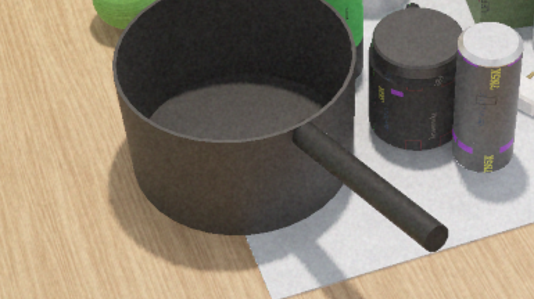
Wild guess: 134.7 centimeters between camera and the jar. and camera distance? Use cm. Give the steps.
Real size ~ 7.3 cm
Edges: (368, 74), (454, 82)
Size in pixels = sqrt((454 - 368)**2 + (82 - 74)**2) = 86 px
Focal length ~ 1420 px
Distance = focal length * real size / size in pixels = 1420 * 7.3 / 86 = 120.5 cm
